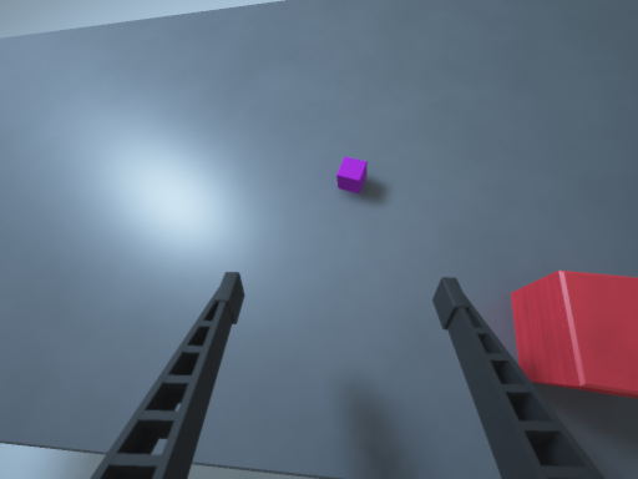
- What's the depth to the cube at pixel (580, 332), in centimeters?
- 13 cm
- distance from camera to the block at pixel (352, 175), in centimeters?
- 22.3 cm
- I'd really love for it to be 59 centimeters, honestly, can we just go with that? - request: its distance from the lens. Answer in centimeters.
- 22.3 cm
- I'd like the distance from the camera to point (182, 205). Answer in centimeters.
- 25.8 cm
